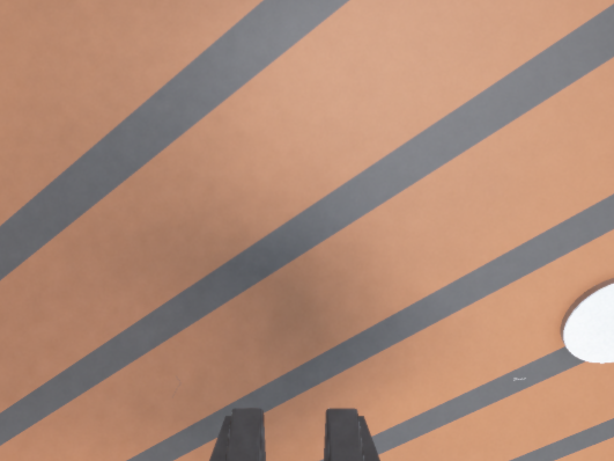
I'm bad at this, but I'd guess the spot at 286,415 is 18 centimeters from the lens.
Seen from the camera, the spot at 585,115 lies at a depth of 9.3 centimeters.
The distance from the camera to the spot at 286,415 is 13 centimeters.
